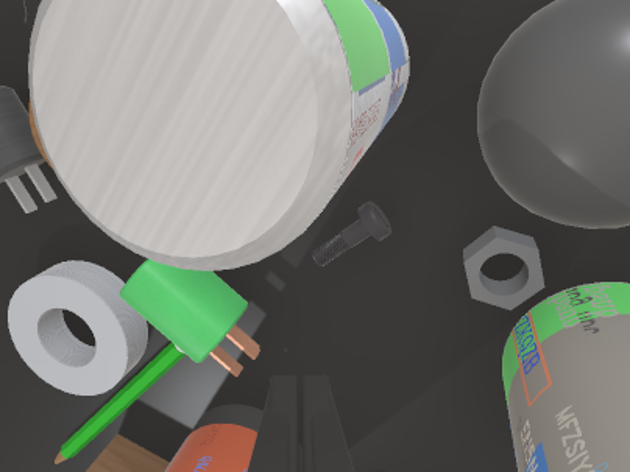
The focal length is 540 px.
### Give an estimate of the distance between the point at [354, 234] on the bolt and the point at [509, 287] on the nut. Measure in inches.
2.4 in

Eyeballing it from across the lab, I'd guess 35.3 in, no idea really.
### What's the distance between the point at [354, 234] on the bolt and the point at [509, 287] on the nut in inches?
2.4 in

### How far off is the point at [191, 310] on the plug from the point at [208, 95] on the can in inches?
5.8 in

